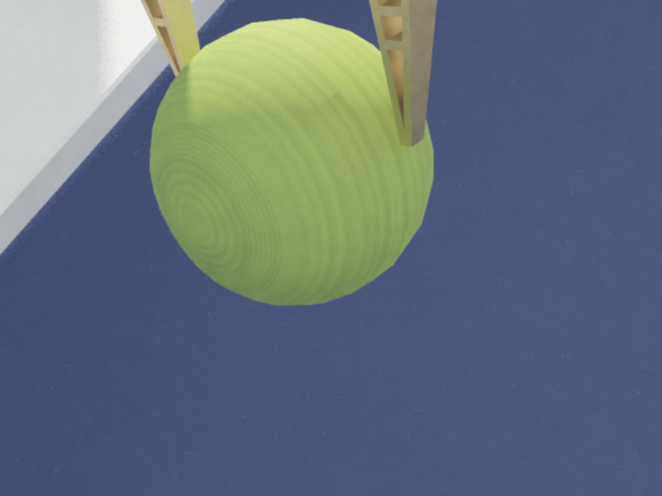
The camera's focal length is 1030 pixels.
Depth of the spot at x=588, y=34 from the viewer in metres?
1.376 m

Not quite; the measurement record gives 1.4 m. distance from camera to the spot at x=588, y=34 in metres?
1.4 m

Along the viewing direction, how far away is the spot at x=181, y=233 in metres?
0.293 m

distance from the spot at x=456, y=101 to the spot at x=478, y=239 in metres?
0.202 m

